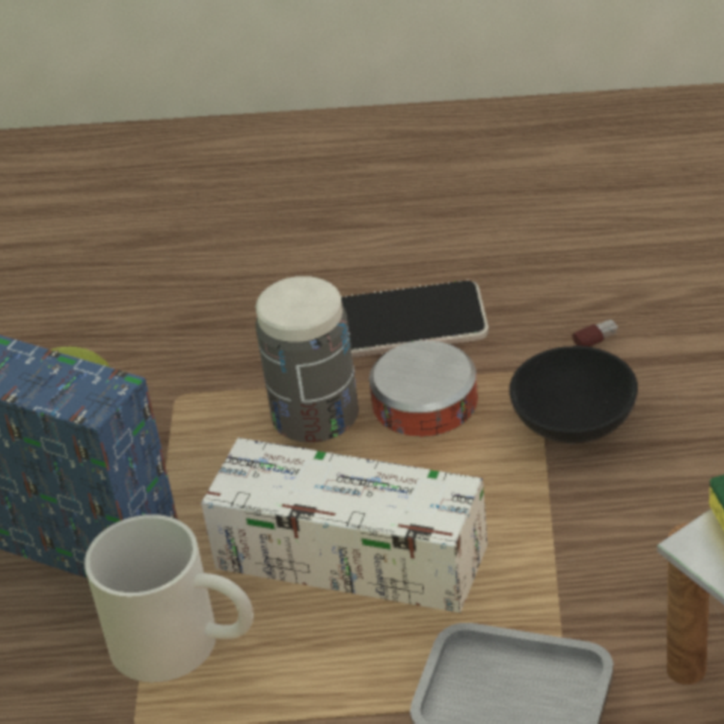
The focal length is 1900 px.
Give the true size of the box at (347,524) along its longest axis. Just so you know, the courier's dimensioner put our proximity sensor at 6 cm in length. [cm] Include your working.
Distance from the camera ≈ 136.5 cm
Opposite edges: (203, 500), (484, 547)
Size in the image = sqrt((484 - 203)^2 + (547 - 500)^2) = 285 px
Physical size = distance from the camera * size in the image / focal length = 136.5 * 285 / 1900 = 20.5 cm
